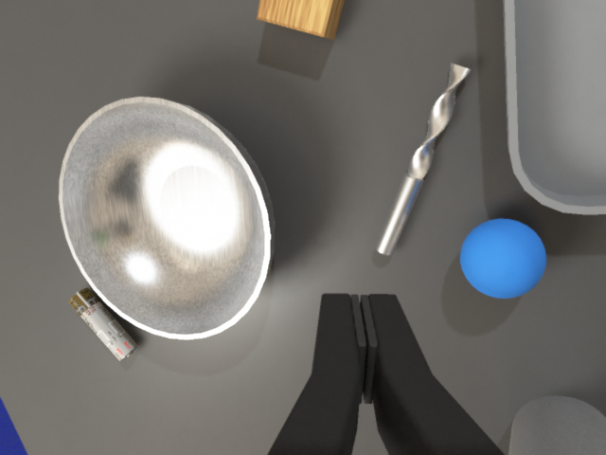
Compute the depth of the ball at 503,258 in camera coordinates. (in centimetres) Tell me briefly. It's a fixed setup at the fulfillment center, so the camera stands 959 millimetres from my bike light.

About 23.9 cm.

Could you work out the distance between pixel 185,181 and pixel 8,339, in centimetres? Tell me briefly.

~27.6 cm

